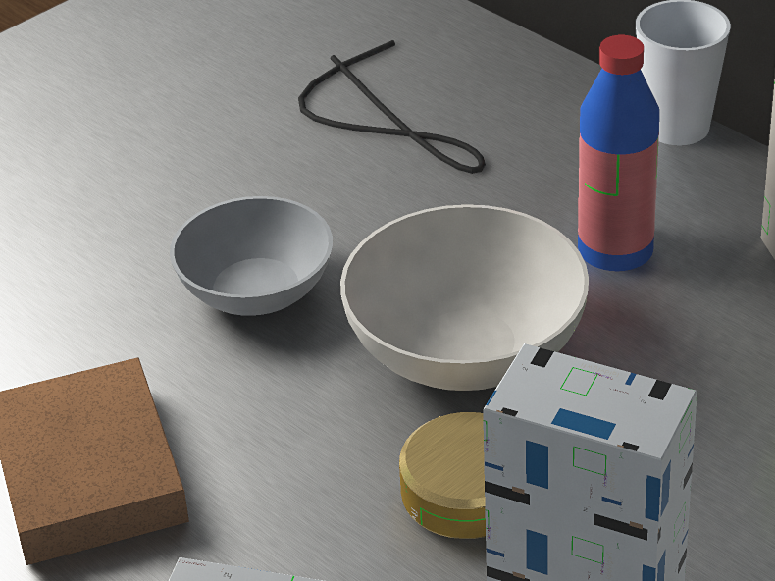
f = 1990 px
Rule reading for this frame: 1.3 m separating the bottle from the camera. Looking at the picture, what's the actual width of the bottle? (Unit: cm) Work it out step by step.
Depth: about 130.0 cm, as given
Endpoints: (580, 152), (657, 153)
Span in the image = sqrt((657 - 580)^2 + (153 - 152)^2) = 77 px
Actual span = depth * span in the image / focal length = 130.0 * 77 / 1990 = 5.0 cm
